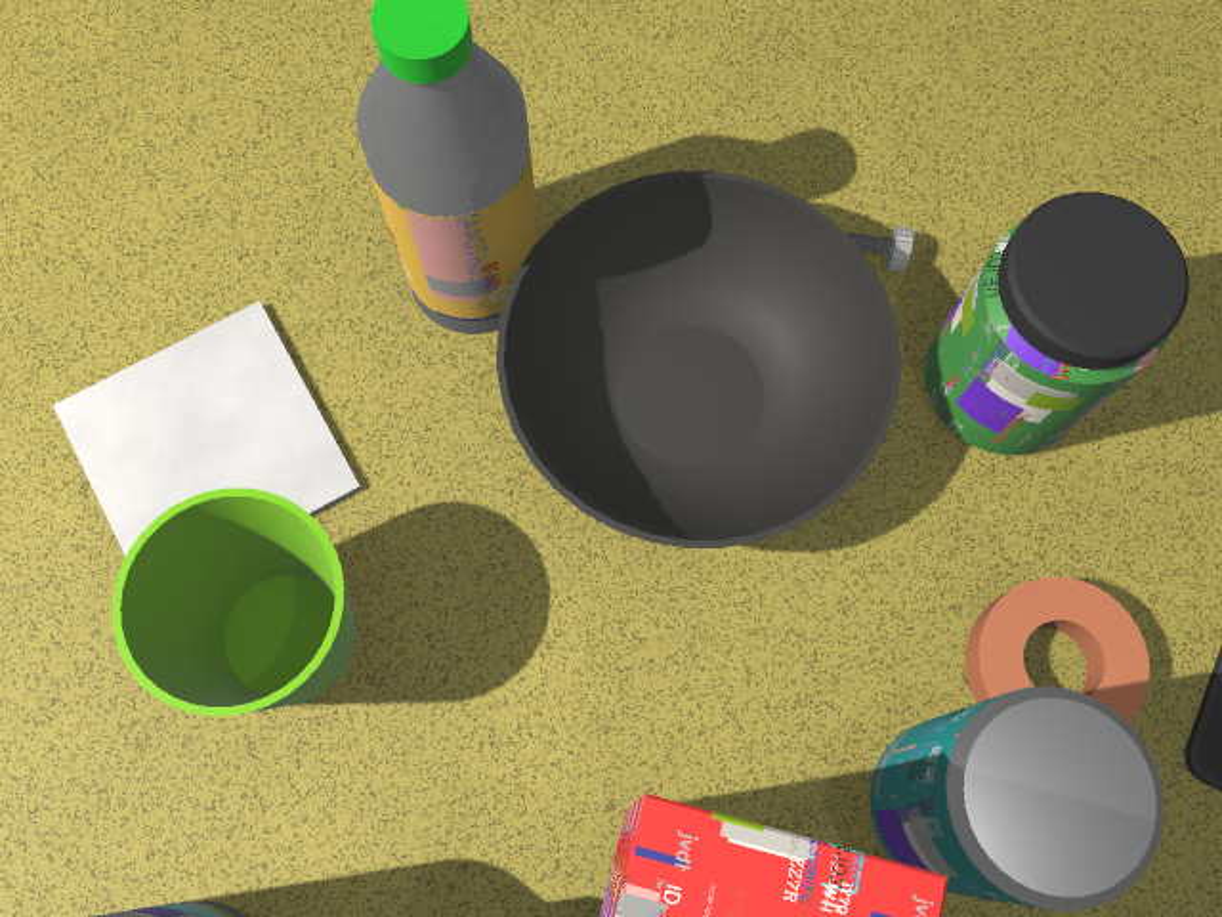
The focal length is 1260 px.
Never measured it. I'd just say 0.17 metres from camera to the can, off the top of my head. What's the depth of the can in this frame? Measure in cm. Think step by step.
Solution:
Actual span ≈ 6.6 cm
Endpoints: (1001, 901), (1036, 686)
Apparent span = √((1036 - 1001)² + (901 - 686)²) = 218 px
Depth = focal length · actual span / apparent span = 1260 · 6.6 / 218 = 38.1 cm
